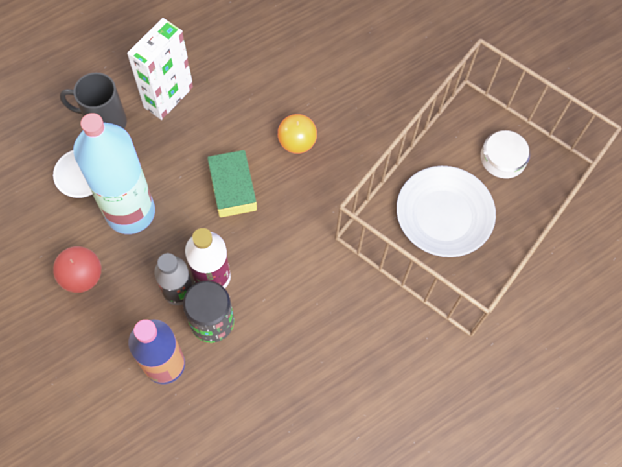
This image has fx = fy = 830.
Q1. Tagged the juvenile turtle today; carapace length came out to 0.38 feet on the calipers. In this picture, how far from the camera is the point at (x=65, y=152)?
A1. 5 feet

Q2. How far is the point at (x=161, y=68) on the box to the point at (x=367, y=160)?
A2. 1.3 feet

